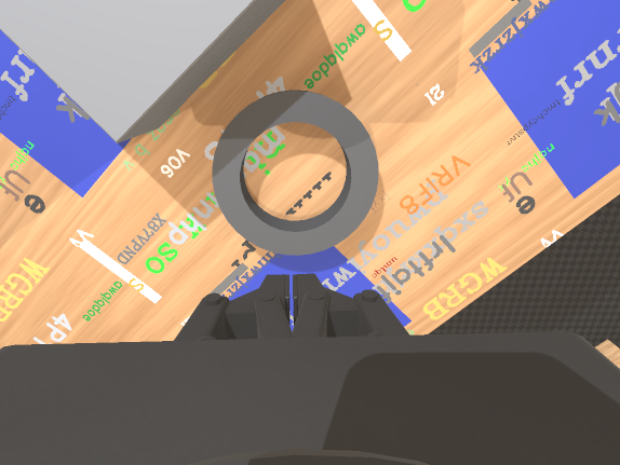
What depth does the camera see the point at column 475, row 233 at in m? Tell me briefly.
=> 0.308 m or so.
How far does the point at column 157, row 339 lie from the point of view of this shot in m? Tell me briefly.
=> Around 0.33 m.
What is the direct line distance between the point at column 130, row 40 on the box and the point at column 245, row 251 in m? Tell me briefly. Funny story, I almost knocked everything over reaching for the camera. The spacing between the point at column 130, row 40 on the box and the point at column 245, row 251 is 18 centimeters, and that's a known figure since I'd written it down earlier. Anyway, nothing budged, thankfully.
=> Straight line: 0.18 m.
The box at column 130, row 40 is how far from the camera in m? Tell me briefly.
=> The depth is 0.198 m.
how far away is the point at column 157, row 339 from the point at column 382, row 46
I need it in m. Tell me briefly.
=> I get 0.318 m.
